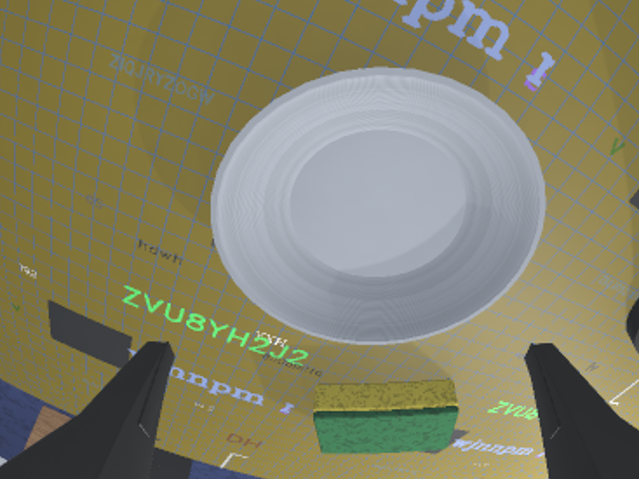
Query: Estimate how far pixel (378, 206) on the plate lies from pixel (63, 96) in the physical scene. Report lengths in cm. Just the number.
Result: 16.9
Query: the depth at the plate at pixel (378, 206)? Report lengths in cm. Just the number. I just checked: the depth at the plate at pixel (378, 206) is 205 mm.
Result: 20.5
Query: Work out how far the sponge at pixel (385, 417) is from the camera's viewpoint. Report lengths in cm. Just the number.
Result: 28.1
